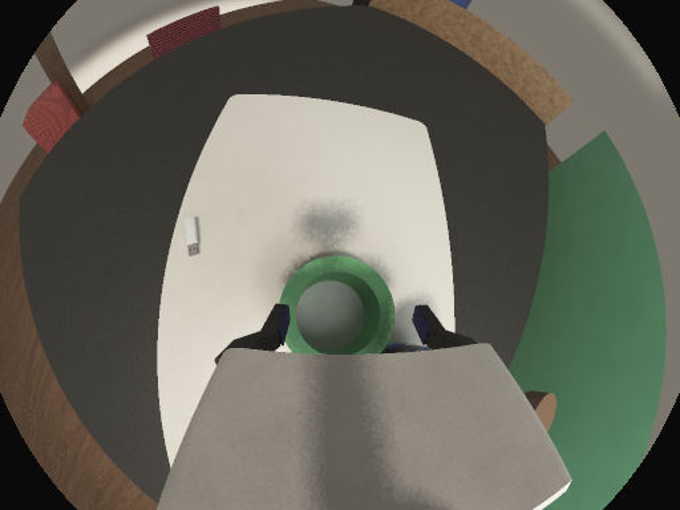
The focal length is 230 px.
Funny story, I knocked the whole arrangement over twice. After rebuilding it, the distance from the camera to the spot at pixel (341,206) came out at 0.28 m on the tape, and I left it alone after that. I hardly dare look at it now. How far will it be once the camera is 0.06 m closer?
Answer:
0.22 m
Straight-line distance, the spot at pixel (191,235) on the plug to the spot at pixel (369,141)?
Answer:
0.284 m
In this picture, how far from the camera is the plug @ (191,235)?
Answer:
0.223 m
